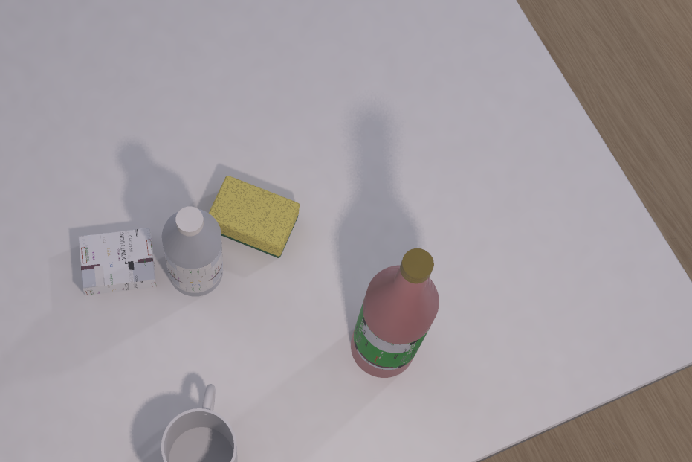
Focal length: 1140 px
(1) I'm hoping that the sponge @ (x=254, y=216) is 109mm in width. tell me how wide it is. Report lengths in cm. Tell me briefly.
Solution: Approximately 7.2 cm.
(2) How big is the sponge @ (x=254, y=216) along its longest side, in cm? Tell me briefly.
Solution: Looks like 10.1 cm.
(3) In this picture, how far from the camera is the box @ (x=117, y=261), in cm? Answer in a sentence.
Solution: The box @ (x=117, y=261) sits about 137.9 cm away.
